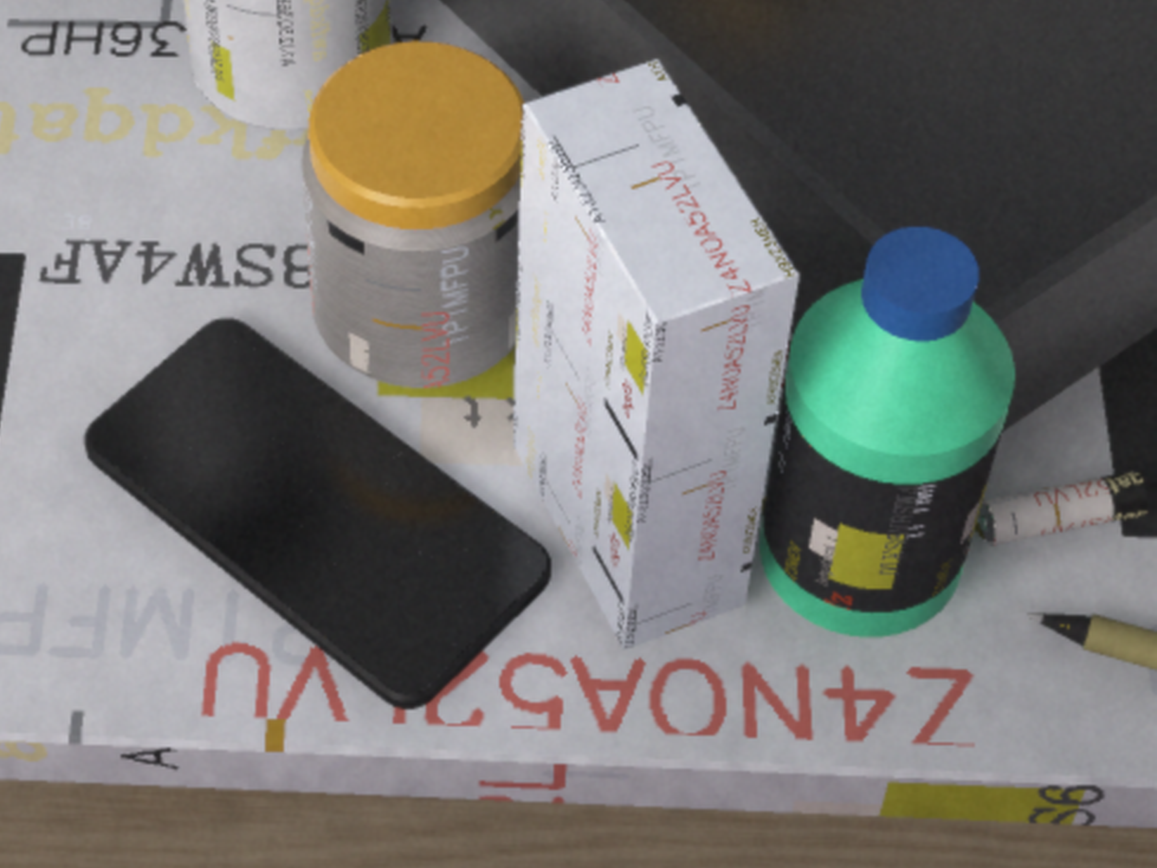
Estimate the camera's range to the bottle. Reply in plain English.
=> I'd estimate 29.9 inches.
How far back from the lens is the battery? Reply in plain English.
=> Maybe 33.4 inches.
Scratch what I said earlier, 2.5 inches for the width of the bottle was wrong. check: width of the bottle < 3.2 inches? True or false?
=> true
